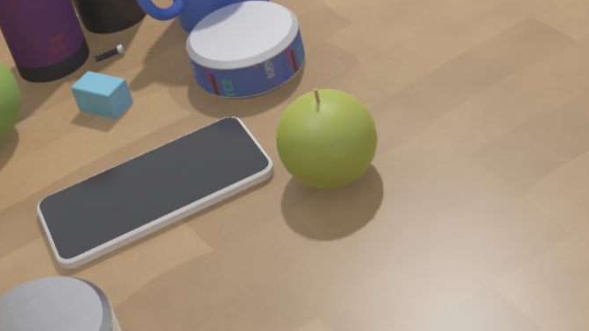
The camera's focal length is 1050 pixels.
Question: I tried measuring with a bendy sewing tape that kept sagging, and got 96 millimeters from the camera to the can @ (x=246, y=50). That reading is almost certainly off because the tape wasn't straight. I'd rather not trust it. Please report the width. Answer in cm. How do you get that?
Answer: Depth ~ 76.3 cm
Edges: (190, 62), (300, 37)
Size in the image = sqrt((300 - 190)**2 + (62 - 37)**2) = 113 px
True size = depth * size in the image / focal length = 76.3 * 113 / 1050 = 8.2 cm
